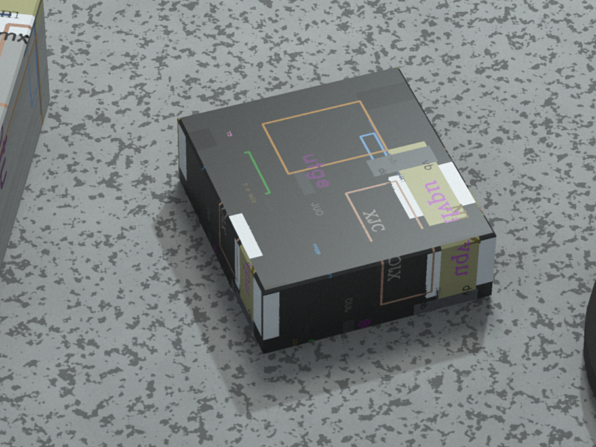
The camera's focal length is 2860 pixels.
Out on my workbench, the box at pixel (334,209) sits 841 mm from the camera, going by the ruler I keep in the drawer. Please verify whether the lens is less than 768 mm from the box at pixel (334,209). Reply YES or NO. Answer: NO.
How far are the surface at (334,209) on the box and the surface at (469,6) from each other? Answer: 136 mm.
